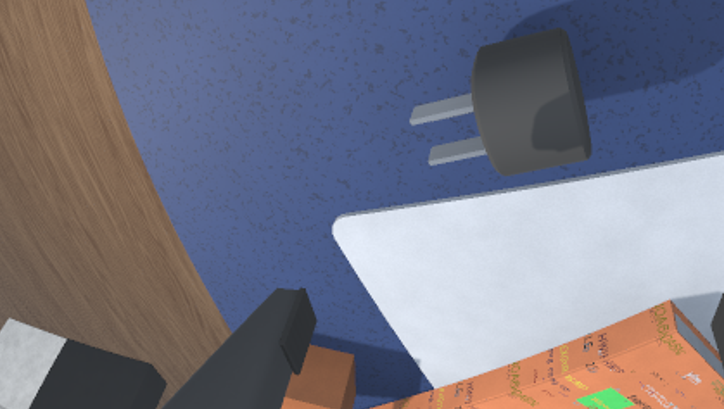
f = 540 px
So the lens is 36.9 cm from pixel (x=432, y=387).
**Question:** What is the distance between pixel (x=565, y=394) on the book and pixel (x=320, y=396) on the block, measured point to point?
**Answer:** 15.2 cm

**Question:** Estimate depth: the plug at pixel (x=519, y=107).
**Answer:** 15.4 cm

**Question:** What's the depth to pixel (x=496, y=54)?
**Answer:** 16.6 cm

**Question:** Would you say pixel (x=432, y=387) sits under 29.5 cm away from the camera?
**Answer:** no

